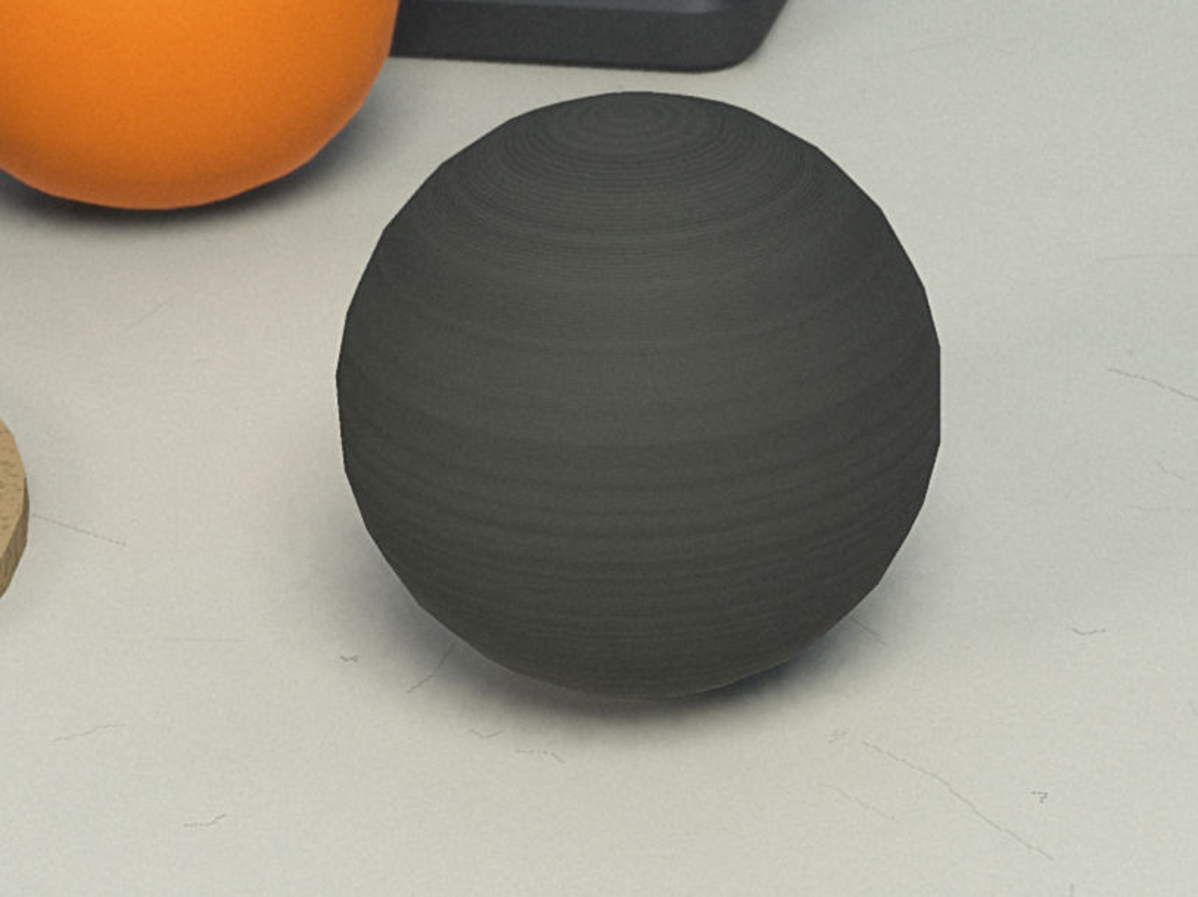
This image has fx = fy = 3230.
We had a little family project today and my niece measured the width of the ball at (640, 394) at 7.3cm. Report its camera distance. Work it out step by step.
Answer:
Actual size ≈ 7.3 cm, as given
Opposite edges: (338, 394), (940, 394)
Apparent size = 940 - 338 = 602 px
Distance = focal length * actual size / apparent size = 3230 * 7.3 / 602 = 39.2 cm
